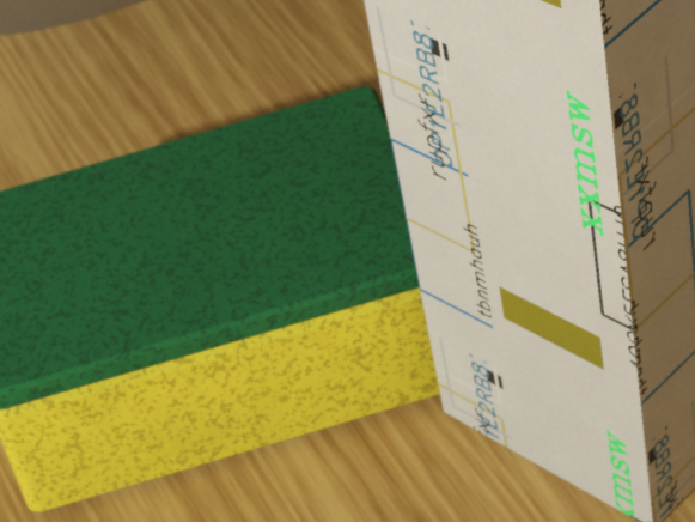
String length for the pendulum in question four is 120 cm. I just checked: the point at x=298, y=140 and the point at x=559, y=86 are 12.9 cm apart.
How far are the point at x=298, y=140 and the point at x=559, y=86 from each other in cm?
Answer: 12.9 cm.
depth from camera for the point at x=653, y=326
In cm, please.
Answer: 42.3 cm.
